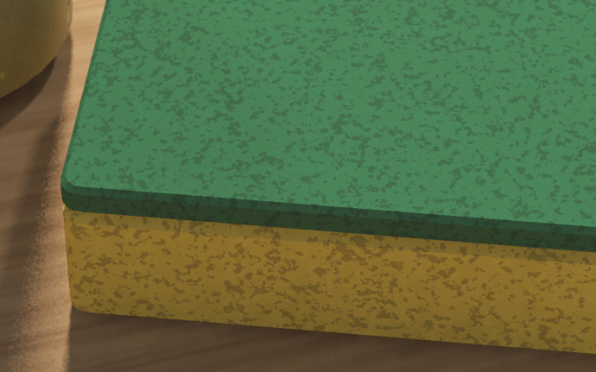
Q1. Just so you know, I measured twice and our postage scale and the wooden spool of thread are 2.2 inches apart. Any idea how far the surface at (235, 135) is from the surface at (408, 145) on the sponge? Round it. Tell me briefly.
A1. 1 inch

